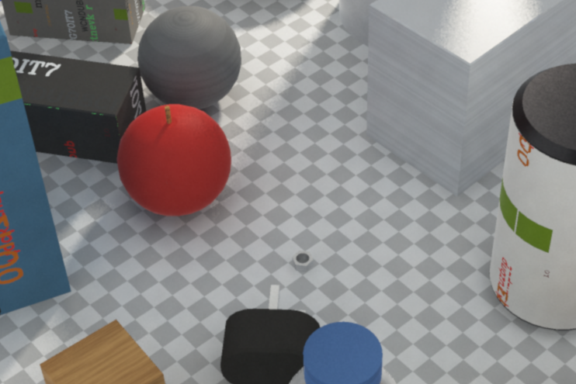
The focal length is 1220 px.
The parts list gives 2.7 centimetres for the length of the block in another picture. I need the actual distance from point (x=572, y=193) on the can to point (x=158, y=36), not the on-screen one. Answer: About 26.4 centimetres.
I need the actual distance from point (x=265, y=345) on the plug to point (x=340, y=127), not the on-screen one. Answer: About 18.5 centimetres.
